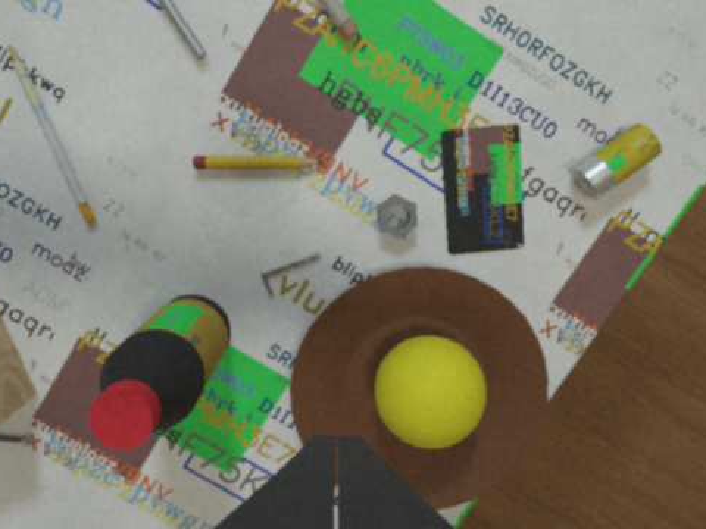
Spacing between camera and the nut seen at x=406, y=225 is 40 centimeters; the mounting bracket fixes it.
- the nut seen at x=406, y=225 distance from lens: 40 centimeters.
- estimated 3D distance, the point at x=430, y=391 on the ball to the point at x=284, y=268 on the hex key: 13.1 centimeters.
